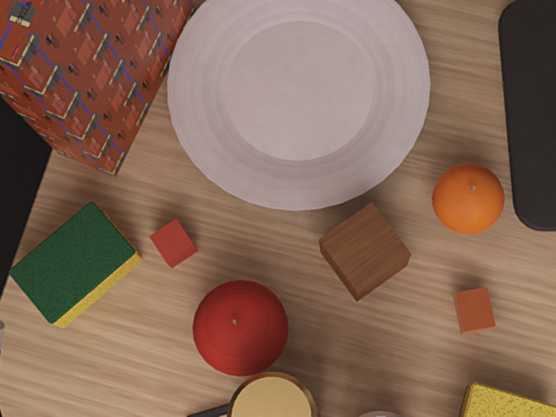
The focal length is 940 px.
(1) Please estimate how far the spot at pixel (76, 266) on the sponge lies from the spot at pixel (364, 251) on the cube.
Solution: Roughly 24.6 centimeters
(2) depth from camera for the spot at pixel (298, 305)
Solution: Roughly 81.9 centimeters
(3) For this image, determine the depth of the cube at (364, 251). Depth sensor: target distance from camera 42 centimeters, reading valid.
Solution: 42 centimeters
